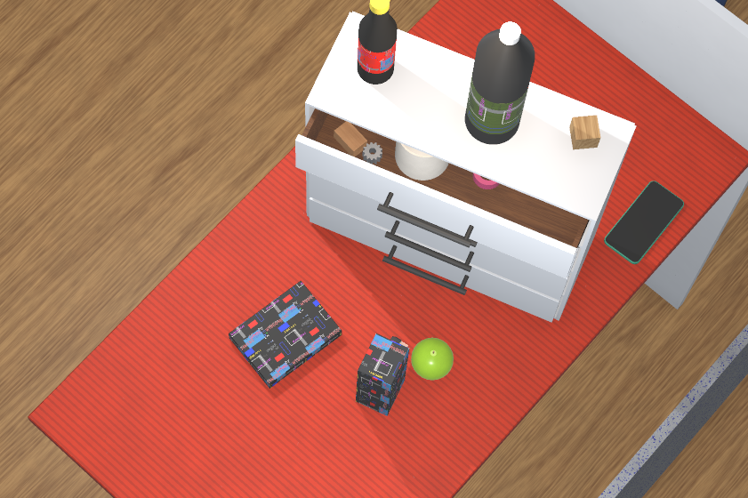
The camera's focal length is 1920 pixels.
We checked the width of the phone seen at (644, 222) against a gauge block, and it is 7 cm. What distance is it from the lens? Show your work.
Actual span: about 7.0 cm, as given
Opposite edges: (628, 209), (660, 235)
Apparent span = sqrt((660 - 628)^2 + (235 - 209)^2) = 41 px
Distance from the camera = focal length * actual span / apparent span = 1920 * 7.0 / 41 = 327.8 cm
